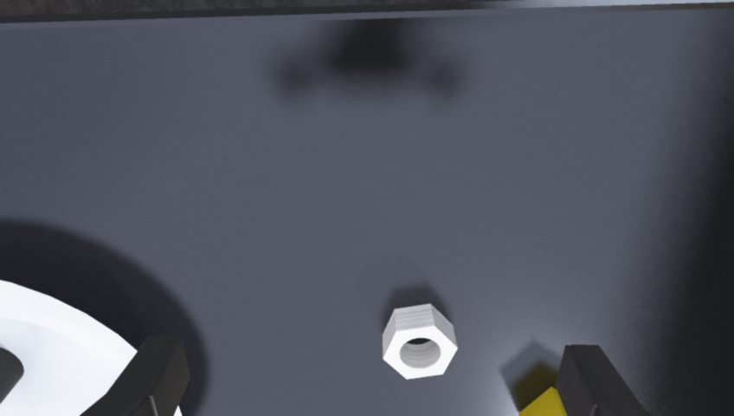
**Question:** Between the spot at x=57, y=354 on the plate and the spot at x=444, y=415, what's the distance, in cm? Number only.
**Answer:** 21.5

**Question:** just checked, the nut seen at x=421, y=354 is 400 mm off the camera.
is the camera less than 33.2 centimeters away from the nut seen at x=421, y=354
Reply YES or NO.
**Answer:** NO.

